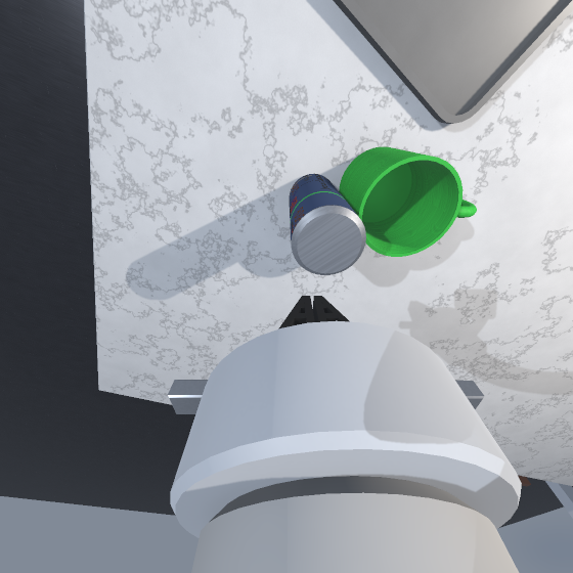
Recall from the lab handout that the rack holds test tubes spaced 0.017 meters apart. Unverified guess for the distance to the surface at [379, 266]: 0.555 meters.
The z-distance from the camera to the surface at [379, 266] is 0.331 meters.
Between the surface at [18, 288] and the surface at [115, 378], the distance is 1.206 meters.
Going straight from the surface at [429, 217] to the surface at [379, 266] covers 0.107 meters.
